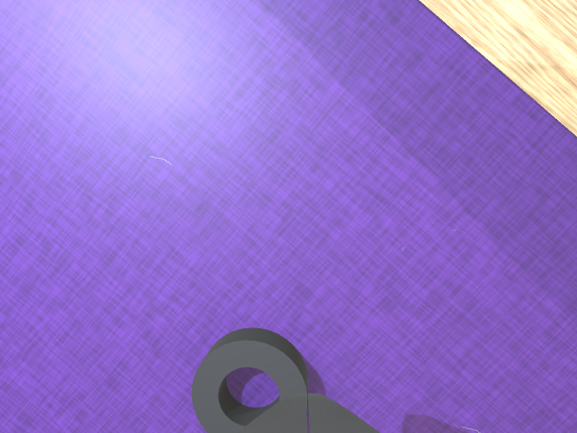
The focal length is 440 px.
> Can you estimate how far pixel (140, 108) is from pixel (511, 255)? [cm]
21
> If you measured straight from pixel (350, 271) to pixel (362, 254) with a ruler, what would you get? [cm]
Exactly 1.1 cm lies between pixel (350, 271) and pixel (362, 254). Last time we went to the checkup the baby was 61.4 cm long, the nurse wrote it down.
1.1
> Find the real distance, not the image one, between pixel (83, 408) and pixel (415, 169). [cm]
22.5
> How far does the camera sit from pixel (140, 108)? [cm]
23
